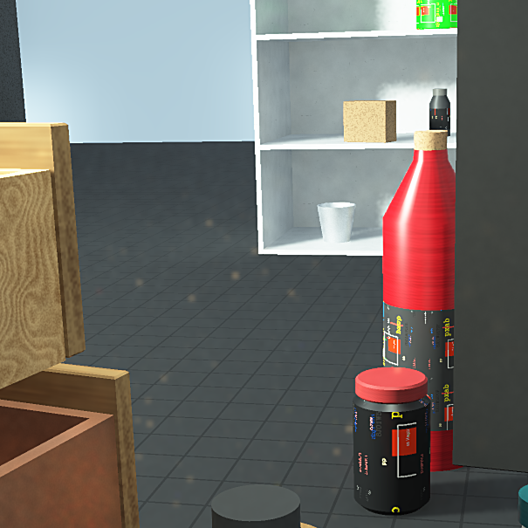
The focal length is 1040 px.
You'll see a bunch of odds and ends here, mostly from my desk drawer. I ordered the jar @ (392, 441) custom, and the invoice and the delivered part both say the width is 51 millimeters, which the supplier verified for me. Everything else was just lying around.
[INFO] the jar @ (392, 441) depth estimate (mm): 686
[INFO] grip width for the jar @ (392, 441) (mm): 51
